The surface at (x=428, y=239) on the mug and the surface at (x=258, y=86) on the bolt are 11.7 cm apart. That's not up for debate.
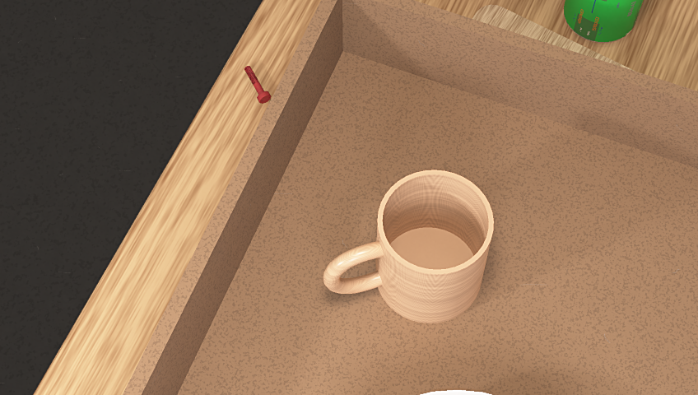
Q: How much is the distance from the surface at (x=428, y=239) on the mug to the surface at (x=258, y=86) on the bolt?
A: 11.7 cm
